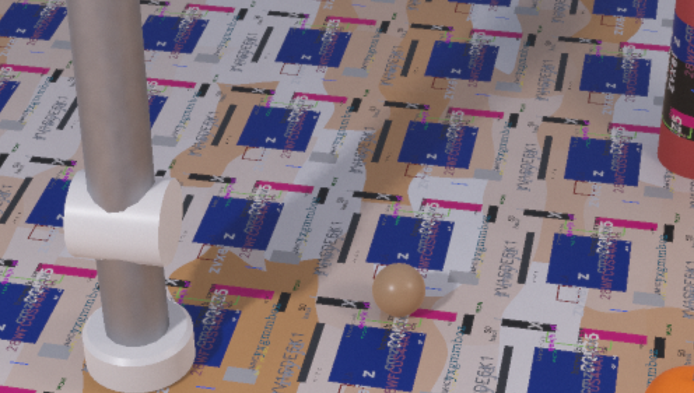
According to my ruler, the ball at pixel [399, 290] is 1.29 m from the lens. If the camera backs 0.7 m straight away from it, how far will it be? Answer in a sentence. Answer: Going by the figure you gave, it's 1.99 m.
